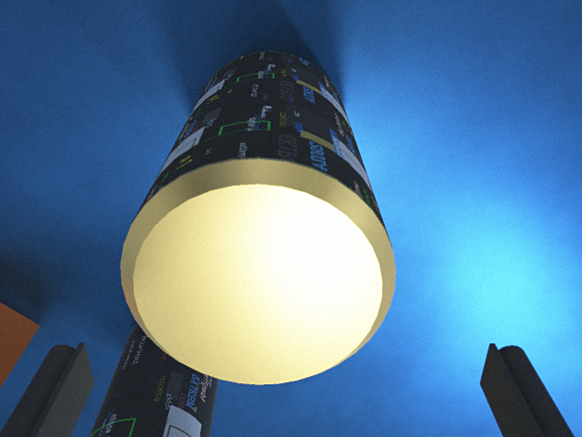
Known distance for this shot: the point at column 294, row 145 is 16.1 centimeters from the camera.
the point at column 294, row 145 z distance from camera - 16.1 centimeters
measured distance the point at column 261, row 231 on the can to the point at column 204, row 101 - 10.4 centimeters
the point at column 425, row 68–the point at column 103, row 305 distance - 28.1 centimeters
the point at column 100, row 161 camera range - 32.3 centimeters
